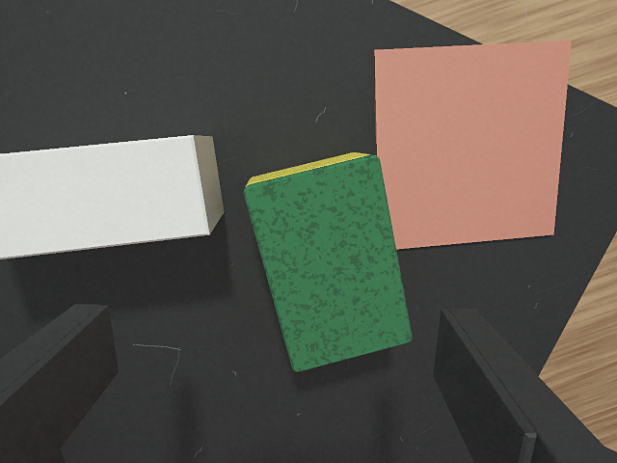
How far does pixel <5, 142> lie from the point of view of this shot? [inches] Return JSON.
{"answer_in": 6.8}

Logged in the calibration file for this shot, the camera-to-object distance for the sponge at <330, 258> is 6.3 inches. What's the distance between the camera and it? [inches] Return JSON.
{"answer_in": 6.3}

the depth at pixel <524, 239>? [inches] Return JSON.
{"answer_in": 8.3}

